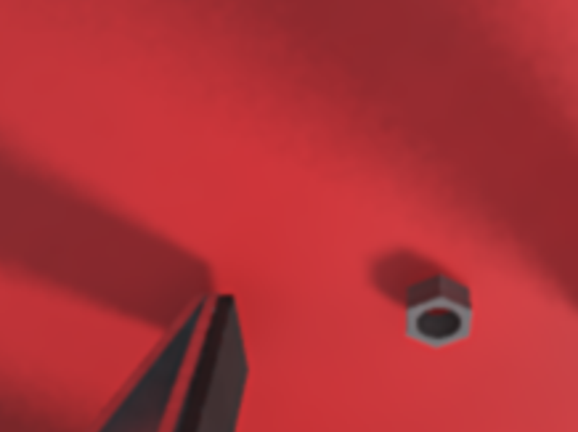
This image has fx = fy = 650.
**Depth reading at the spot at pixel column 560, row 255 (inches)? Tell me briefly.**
Depth: 3.6 inches.

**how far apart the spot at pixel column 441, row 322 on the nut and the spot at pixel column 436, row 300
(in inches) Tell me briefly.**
Close to 0.4 inches.

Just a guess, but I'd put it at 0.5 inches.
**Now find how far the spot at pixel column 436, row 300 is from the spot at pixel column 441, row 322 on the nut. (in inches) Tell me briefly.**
Looks like 0.4 inches.

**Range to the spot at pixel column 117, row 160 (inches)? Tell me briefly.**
3.6 inches, roughly.

